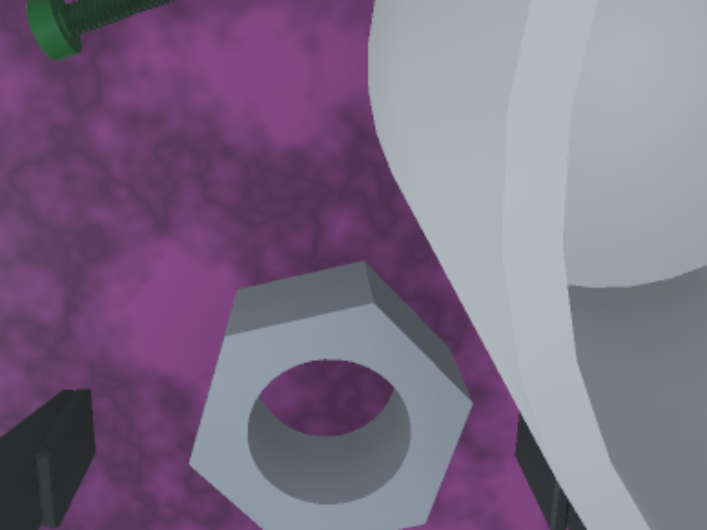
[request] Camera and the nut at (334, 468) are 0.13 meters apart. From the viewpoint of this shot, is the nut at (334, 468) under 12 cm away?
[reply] No
